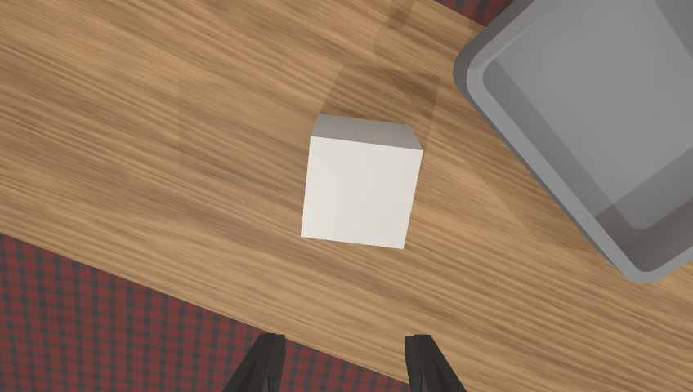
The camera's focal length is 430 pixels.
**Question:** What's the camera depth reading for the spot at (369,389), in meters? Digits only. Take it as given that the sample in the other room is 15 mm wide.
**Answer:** 0.318

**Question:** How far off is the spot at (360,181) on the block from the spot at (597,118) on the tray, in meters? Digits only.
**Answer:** 0.141

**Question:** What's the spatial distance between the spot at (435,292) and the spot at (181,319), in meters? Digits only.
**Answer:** 0.173

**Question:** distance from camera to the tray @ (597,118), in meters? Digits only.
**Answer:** 0.237

